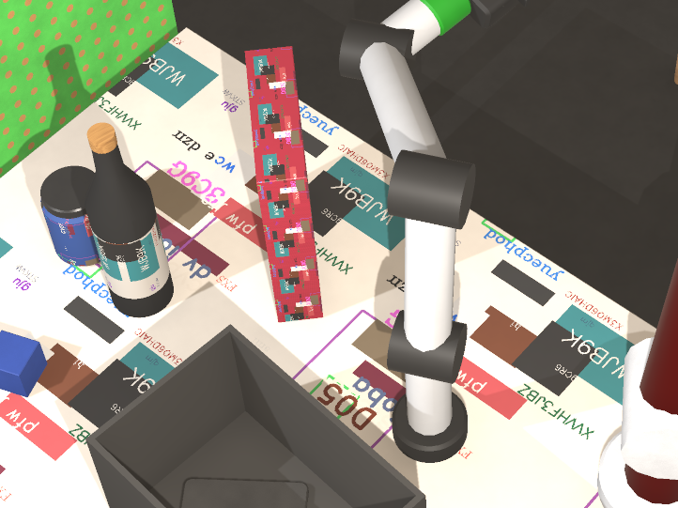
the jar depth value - 2.05 m
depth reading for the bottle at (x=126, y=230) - 1.95 m
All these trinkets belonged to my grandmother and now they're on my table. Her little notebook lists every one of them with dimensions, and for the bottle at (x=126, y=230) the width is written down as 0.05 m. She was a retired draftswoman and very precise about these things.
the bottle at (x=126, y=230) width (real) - 0.05 m
